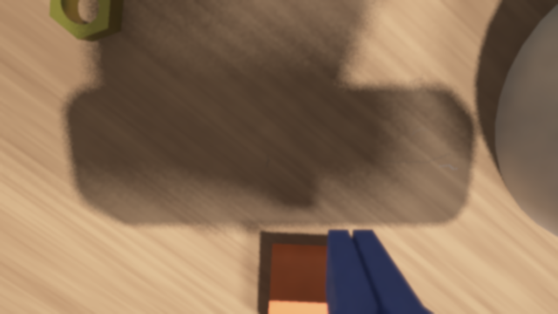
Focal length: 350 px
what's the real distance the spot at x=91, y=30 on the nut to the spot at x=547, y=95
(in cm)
roughly 12.2 centimetres
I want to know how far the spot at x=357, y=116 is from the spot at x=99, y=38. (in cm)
roughly 8.1 centimetres
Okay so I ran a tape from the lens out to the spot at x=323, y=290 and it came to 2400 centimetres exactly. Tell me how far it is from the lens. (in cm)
About 9.6 centimetres, going by the photo. Is 2400 centimetres a typo?
